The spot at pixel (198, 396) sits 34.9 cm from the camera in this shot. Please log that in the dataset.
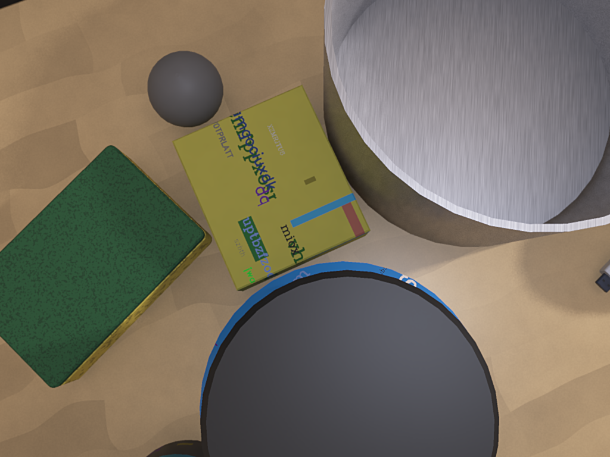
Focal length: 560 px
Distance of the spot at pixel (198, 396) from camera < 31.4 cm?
no
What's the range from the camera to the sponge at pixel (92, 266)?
around 32.5 cm
